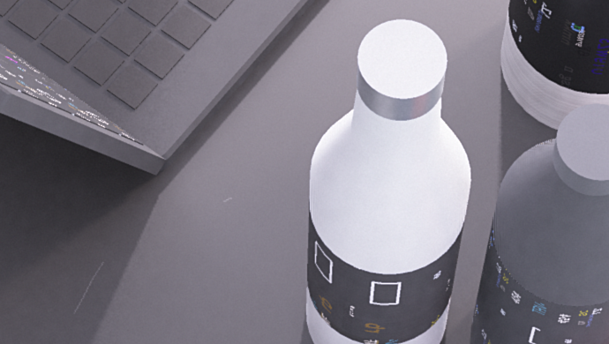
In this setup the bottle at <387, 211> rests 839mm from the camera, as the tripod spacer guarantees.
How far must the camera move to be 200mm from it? 639mm
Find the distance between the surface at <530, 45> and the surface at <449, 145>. 157mm
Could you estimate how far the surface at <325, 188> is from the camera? 853mm
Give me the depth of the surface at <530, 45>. 986mm
